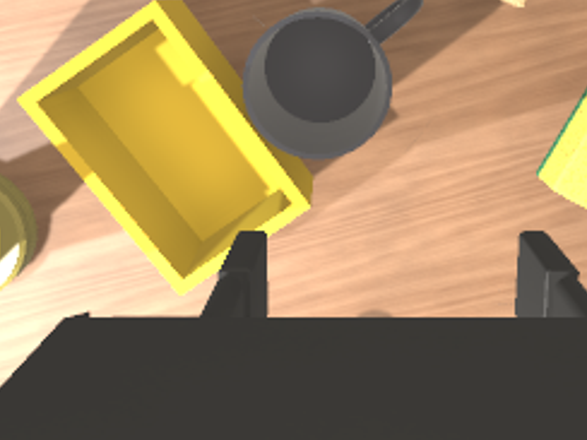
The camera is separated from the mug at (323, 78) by 421 mm.
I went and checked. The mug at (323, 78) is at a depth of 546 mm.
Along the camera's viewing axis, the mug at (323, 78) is 546 mm out.
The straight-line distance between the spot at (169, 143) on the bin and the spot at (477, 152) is 268 mm.
